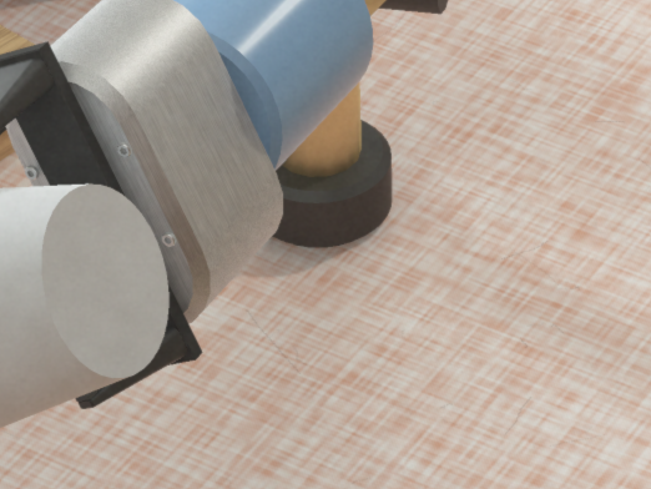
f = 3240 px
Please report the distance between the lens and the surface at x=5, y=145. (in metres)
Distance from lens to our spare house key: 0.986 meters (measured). Approximately 1.609 meters.
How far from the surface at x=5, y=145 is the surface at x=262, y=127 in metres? Approximately 0.523 meters.
